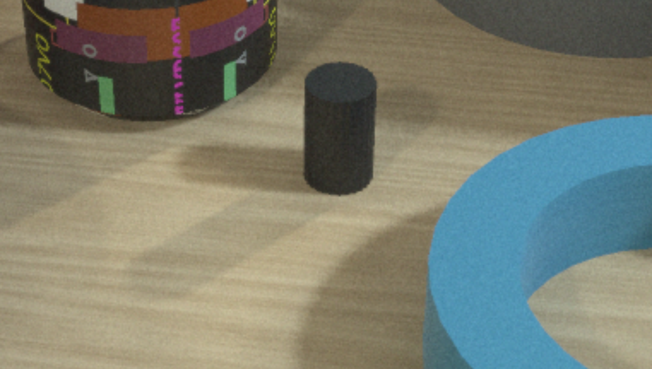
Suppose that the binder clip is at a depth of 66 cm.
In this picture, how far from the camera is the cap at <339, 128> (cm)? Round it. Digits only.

39

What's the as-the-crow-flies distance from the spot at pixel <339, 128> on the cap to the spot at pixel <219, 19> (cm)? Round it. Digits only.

4

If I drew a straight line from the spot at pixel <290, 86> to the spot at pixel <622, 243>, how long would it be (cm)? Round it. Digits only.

10

